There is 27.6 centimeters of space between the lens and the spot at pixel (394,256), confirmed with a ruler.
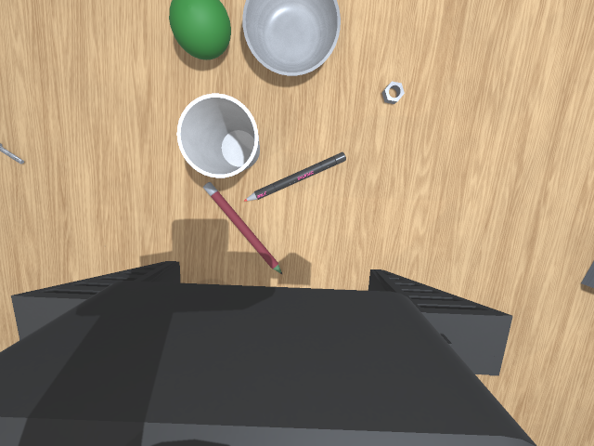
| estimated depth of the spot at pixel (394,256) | 27.6 centimeters |
